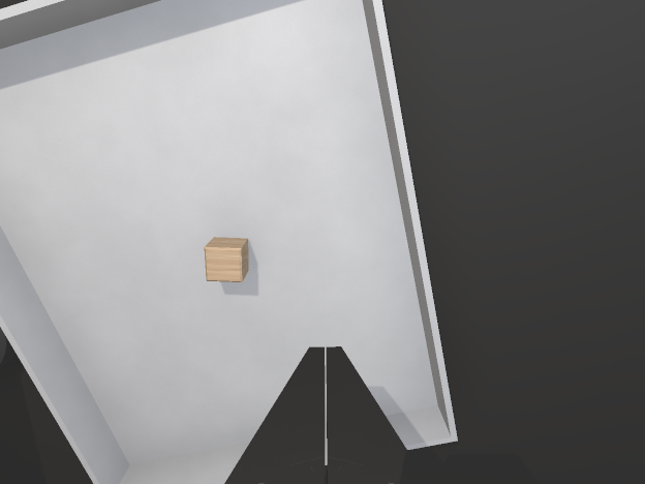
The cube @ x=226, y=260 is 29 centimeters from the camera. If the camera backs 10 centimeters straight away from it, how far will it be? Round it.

39 centimeters

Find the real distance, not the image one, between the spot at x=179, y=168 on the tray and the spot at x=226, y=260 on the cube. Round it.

around 9 centimeters

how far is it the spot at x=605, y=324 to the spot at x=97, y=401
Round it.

around 52 centimeters

